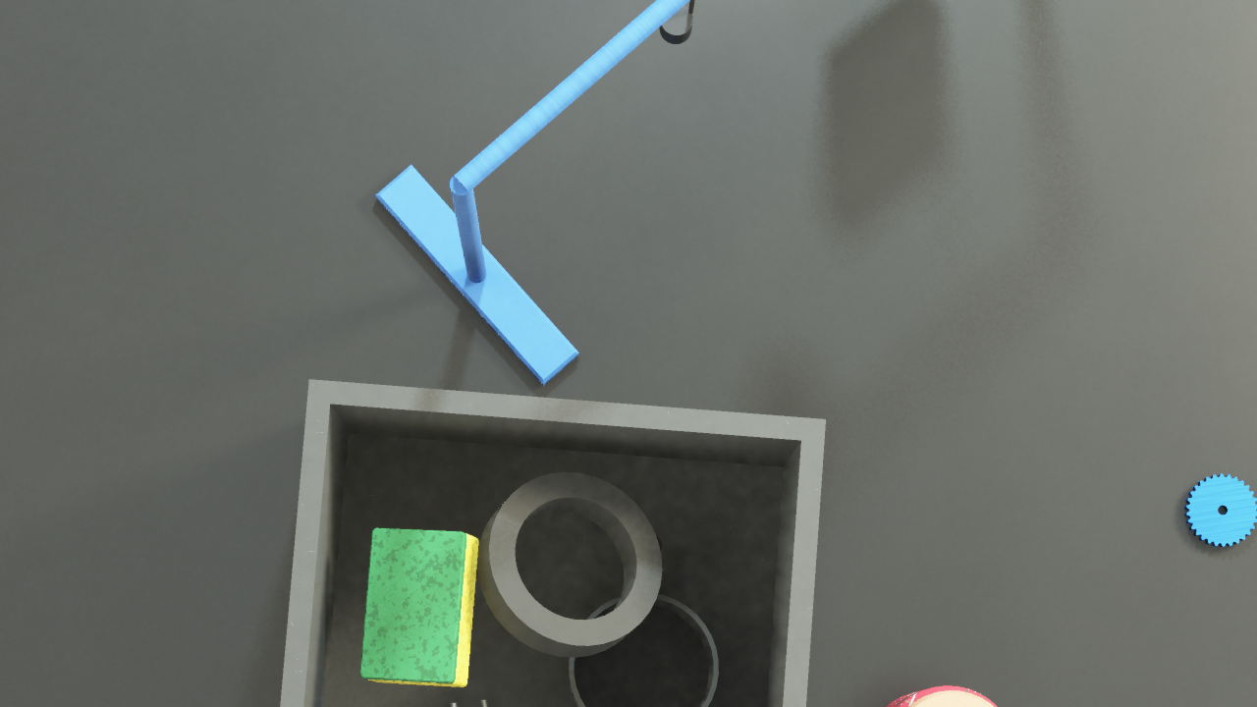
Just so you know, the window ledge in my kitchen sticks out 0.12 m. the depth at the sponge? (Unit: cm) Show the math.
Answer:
True span ≈ 6.2 cm
Edge pixels: (366, 602), (472, 611)
Apparent span = √((472 - 366)² + (611 - 602)²) = 106 px
Focal length ≈ 3410 px
Depth = focal length × true span / apparent span = 3410 × 6.2 / 106 = 199.5 cm
